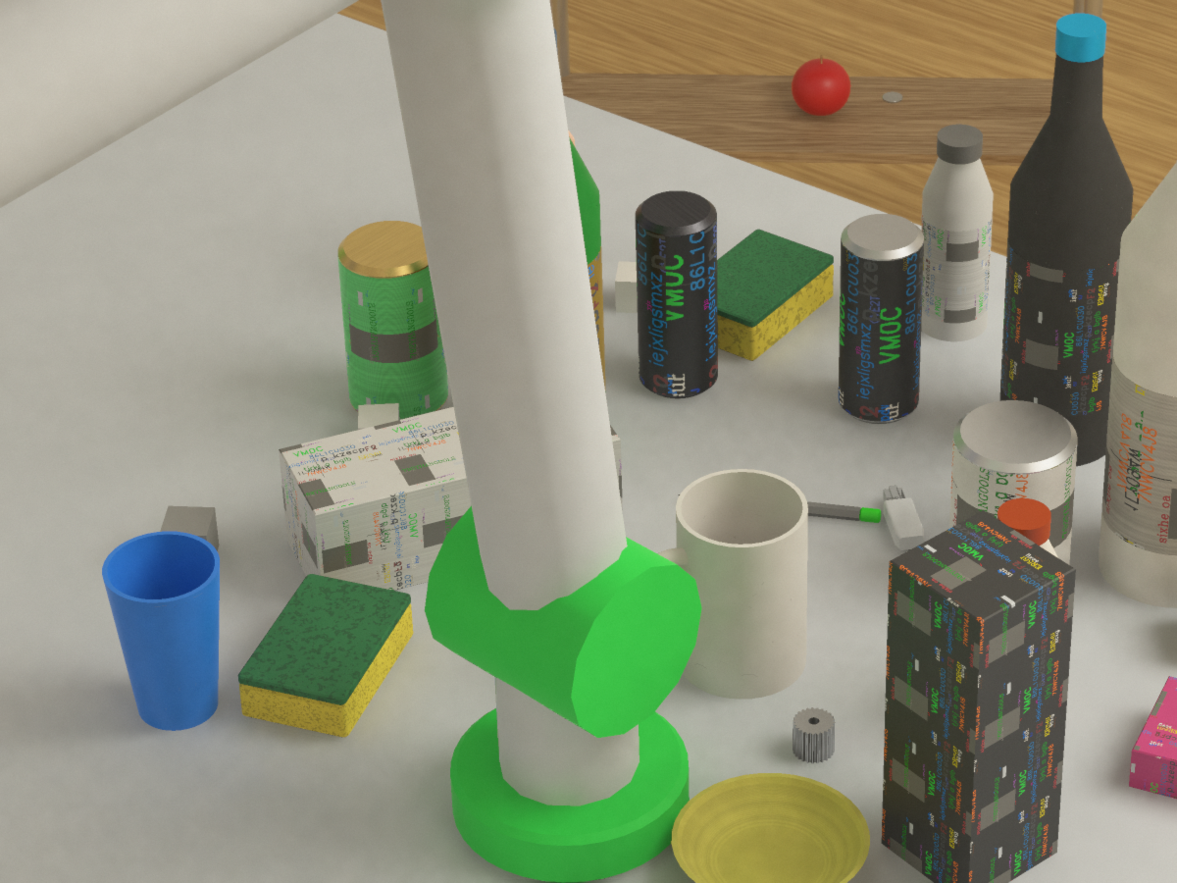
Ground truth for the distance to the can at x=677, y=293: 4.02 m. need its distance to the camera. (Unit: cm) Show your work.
Distance from the camera ≈ 402.0 cm (from the question)
There's nothing to calculate: the depth is 402.0 cm.
